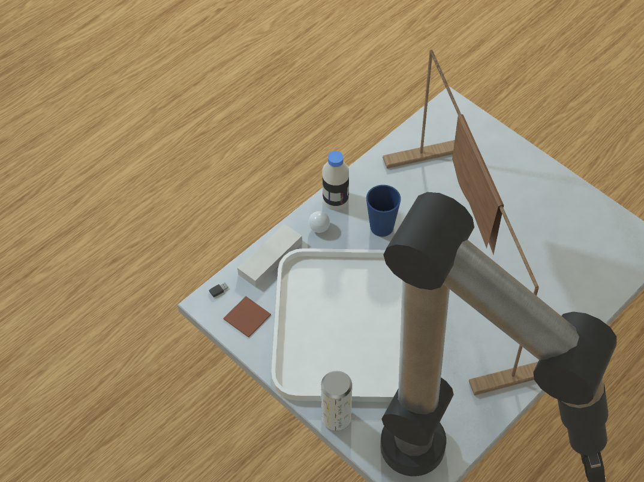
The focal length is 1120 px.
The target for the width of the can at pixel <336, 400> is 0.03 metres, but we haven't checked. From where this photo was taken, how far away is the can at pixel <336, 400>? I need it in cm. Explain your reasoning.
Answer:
Actual span ≈ 5.1 cm
Edges: (321, 400), (351, 400)
Span in the image = 351 − 321 = 30 px
Distance = focal length × actual span / span in the image = 1120 × 5.1 / 30 = 190.4 cm
